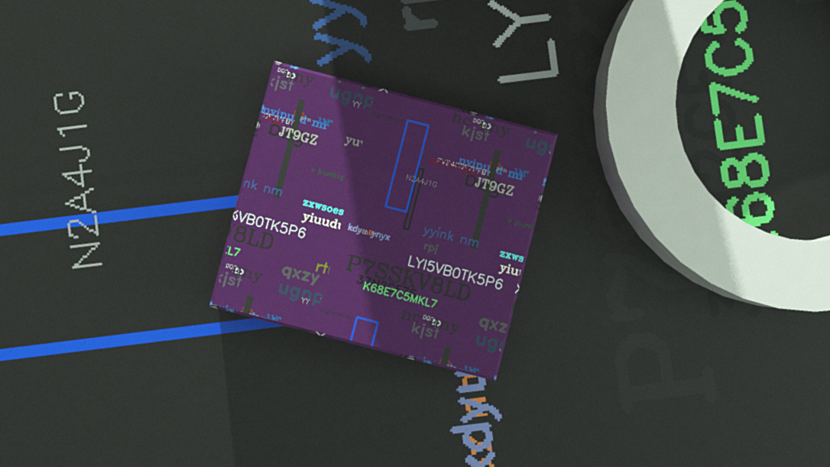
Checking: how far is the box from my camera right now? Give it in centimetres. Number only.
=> 44
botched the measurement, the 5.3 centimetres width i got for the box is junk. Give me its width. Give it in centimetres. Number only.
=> 8.1
